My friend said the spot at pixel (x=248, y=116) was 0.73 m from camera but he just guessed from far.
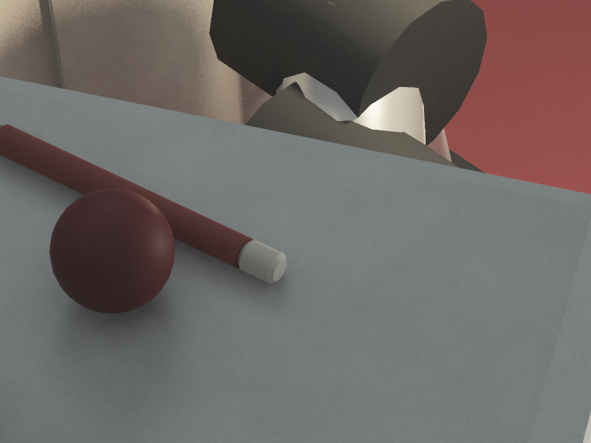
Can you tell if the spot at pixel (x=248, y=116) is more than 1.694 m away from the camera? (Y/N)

N.

